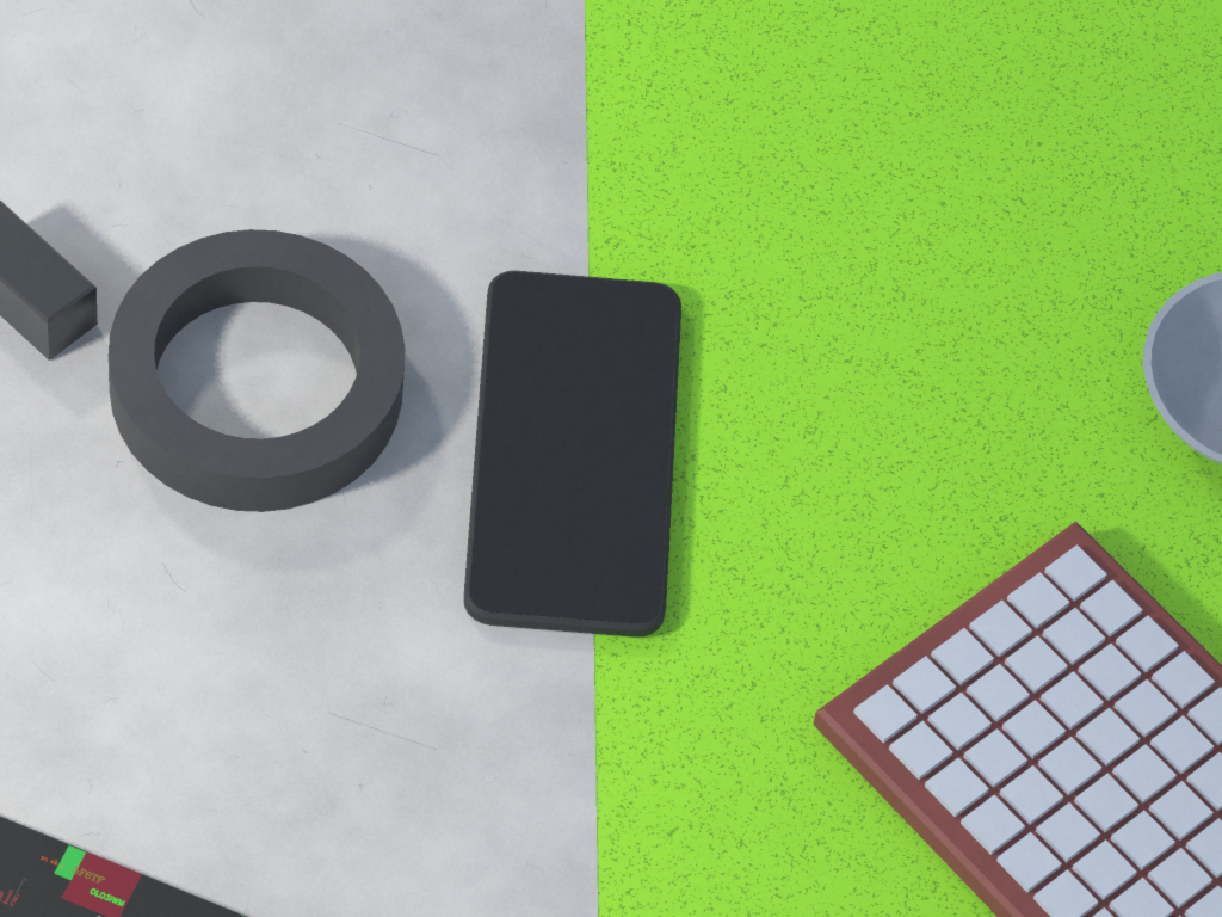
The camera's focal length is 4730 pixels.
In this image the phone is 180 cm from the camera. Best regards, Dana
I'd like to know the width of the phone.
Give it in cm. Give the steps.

Distance from the camera ≈ 180.0 cm (given)
Edge pixels: (475, 446), (673, 461)
Size in the image = √((673 − 475)² + (461 − 446)²) = 199 px
Physical size = distance from the camera × size in the image / focal length = 180.0 × 199 / 4730 = 7.6 cm
